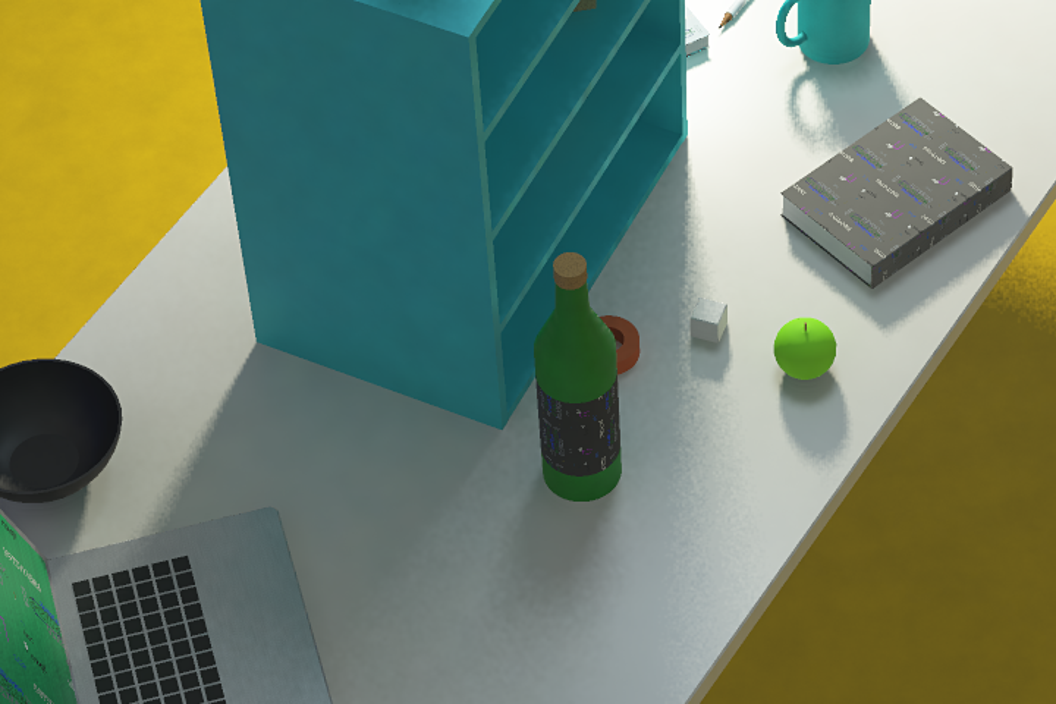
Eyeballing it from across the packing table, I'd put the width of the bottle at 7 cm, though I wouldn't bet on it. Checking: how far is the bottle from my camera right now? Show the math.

Actual size ≈ 7.4 cm
Edge pixels: (535, 379), (616, 374)
Size in the image = √((616 - 535)² + (379 - 374)²) = 81 px
Focal length ≈ 3680 px
Distance = focal length × actual size / size in the image = 3680 × 7.4 / 81 = 336.2 cm
